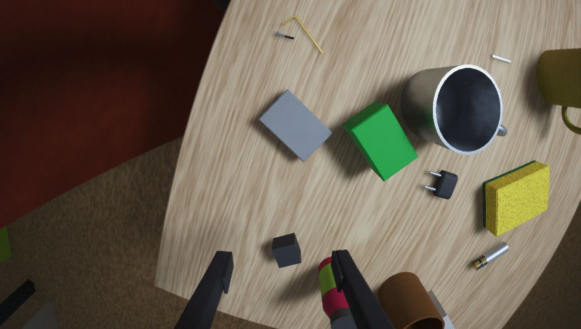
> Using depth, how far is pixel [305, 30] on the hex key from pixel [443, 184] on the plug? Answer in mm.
244
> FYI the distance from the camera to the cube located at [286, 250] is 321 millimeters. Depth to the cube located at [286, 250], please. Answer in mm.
321
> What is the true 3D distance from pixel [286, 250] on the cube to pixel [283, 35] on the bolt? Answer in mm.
243
